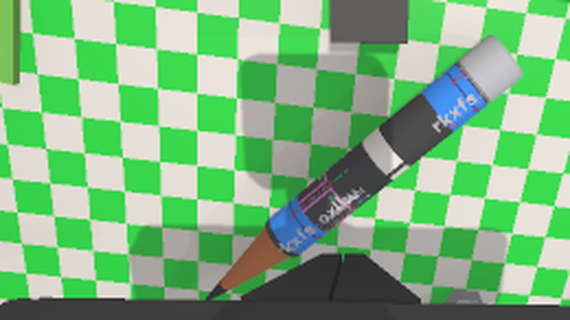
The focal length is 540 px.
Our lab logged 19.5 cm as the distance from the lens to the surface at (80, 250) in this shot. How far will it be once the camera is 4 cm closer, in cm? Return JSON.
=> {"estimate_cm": 15.5}
